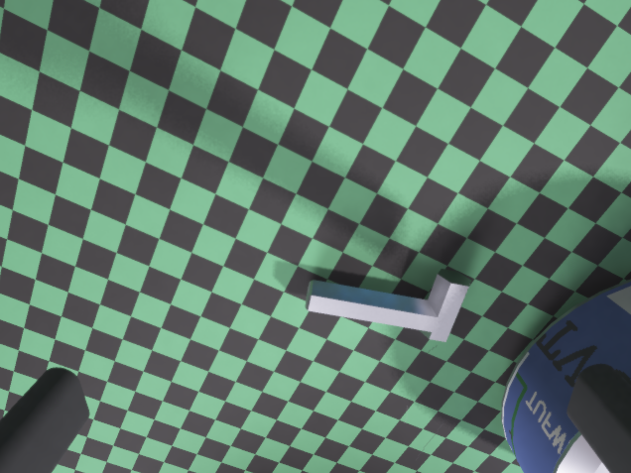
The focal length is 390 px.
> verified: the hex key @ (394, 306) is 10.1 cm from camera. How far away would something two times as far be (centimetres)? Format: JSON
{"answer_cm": 20.2}
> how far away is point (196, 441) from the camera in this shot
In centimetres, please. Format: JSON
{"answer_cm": 13}
